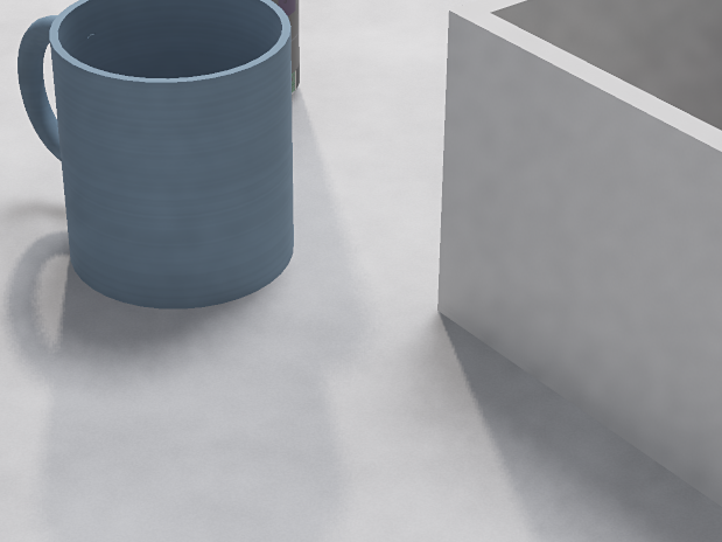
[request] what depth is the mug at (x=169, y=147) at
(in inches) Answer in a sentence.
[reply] The z-distance from the camera to the mug at (x=169, y=147) is 24.4 inches.
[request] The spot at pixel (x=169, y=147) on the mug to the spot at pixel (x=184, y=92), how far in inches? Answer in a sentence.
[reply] From the spot at pixel (x=169, y=147) on the mug to the spot at pixel (x=184, y=92) it is 0.9 inches.
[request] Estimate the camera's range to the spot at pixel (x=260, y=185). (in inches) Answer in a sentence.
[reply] The distance between the lens and the spot at pixel (x=260, y=185) is 25.4 inches.
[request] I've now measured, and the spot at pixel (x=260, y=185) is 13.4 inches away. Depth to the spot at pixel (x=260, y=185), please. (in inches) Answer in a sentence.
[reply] The distance from the camera to the spot at pixel (x=260, y=185) is 13.4 inches.
